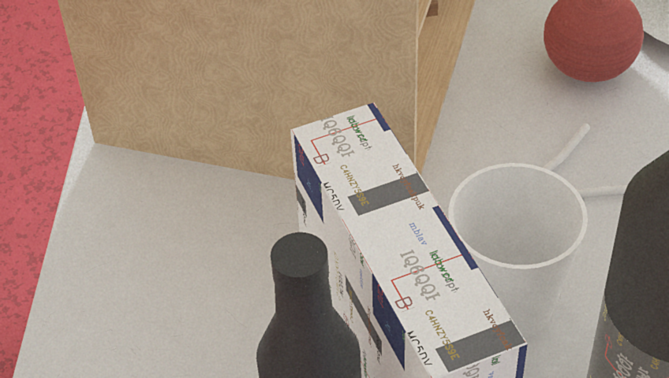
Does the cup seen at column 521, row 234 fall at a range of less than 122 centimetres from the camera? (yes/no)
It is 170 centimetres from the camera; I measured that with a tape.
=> No
